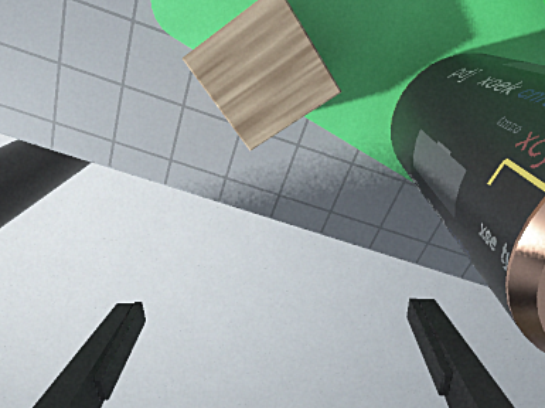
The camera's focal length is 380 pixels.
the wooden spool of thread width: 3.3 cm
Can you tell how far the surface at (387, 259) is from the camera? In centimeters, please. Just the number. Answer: 97.1
